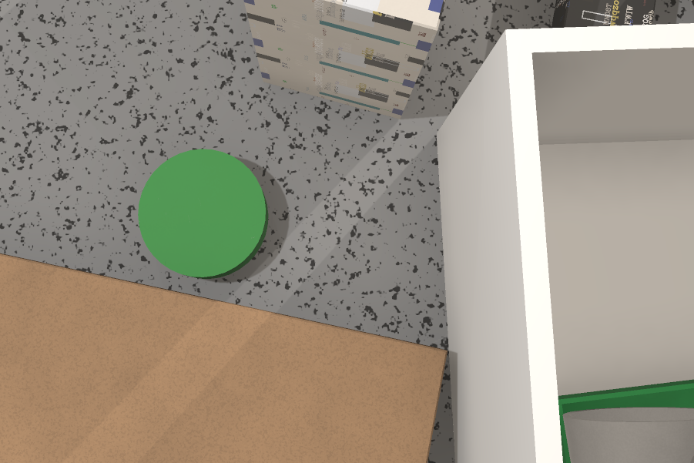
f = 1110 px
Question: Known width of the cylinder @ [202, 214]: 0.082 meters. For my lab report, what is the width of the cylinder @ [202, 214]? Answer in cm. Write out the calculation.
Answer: Real span ≈ 8.2 cm, as given
Answer: 8.2 cm
